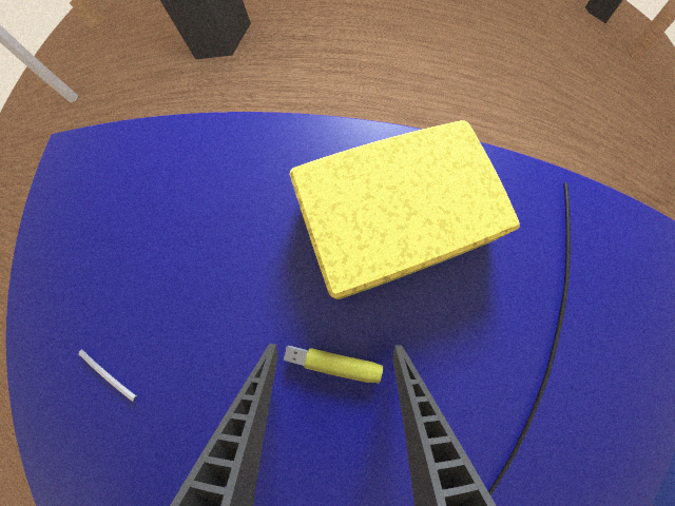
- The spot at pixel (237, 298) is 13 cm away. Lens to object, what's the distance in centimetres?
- 13 cm
